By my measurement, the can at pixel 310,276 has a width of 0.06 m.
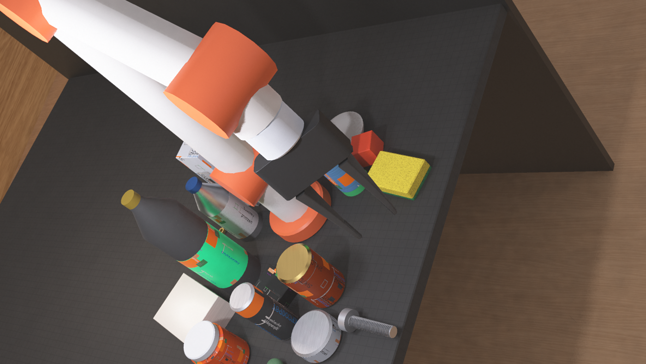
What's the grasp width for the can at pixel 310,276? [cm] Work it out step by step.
True size ~ 6.0 cm, as given
There's nothing to calculate: the width is 6.0 cm.
